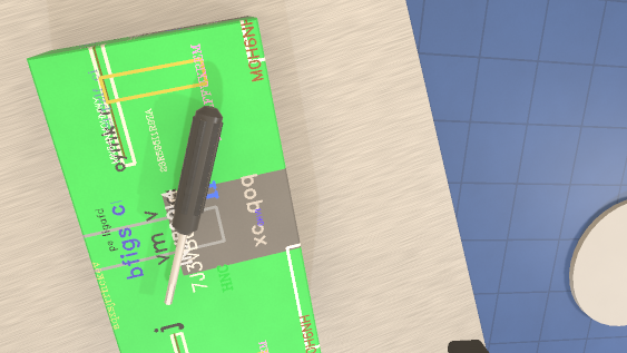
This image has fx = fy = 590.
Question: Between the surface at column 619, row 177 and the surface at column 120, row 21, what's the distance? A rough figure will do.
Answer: About 0.29 m

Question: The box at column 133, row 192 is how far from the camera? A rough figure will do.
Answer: About 0.25 m

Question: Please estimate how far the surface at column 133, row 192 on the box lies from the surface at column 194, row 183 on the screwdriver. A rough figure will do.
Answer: About 0.03 m

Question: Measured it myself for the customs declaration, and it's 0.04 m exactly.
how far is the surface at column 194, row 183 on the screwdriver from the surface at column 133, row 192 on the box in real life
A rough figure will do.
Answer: 0.04 m

